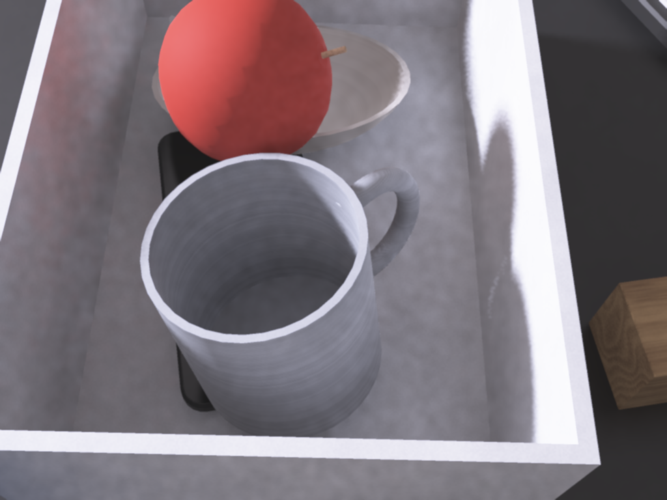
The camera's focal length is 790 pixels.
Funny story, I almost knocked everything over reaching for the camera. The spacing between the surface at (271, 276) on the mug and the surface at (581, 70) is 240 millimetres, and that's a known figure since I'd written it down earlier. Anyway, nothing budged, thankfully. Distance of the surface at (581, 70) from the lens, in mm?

483 millimetres.

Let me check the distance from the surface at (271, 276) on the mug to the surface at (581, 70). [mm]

240 millimetres.

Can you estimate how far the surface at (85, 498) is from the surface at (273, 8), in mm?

201 millimetres.

